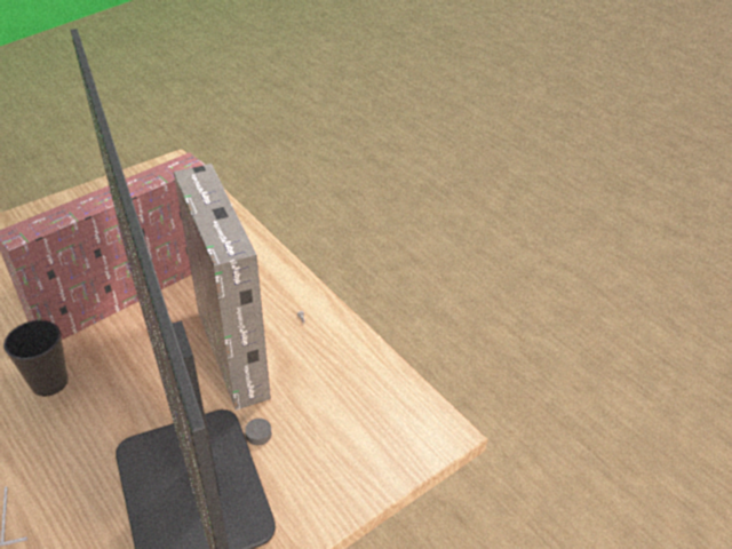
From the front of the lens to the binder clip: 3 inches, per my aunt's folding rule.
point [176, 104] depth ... 132 inches.
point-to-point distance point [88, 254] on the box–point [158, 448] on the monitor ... 12 inches.
